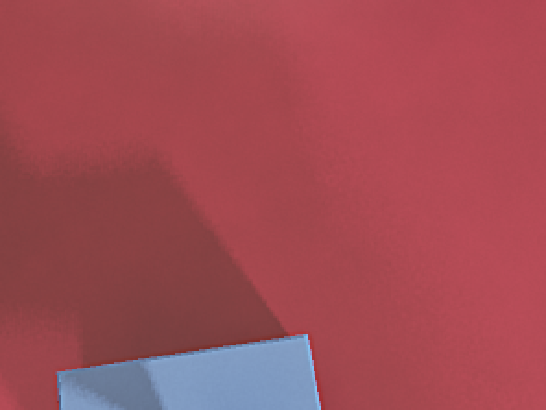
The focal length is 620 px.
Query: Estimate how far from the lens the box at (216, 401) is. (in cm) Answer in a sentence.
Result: I'd estimate 15 cm.
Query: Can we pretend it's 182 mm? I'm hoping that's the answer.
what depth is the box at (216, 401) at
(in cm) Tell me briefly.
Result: Maybe 15 cm.
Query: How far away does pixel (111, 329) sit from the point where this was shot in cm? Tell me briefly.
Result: About 19.1 cm from the camera.
